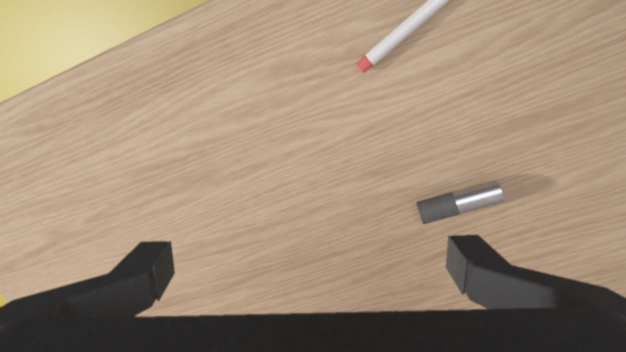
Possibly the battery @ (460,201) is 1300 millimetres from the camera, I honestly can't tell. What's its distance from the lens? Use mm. 377 millimetres
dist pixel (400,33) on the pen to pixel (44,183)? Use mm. 362 millimetres
